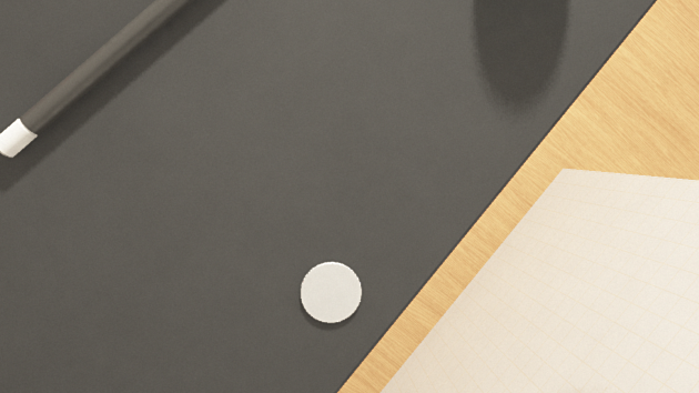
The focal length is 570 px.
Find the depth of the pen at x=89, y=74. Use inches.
8.5in
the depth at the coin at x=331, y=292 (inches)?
9.5in
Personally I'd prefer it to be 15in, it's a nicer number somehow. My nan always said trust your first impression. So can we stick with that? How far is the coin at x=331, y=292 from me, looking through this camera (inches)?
9.5in
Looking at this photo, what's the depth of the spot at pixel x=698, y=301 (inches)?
24in
